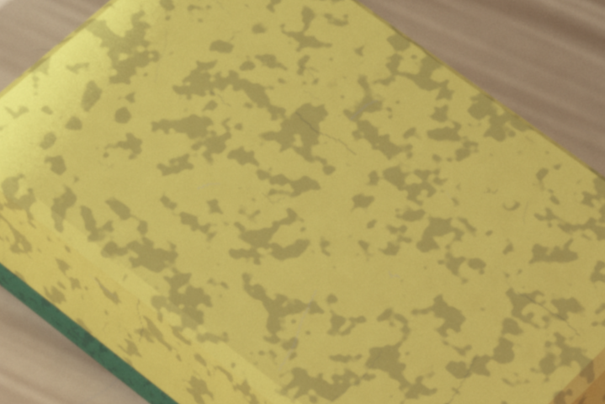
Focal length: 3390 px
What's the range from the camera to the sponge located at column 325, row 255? The depth is 20.9 inches.
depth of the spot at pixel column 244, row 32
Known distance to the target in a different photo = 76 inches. Roughly 21.8 inches.
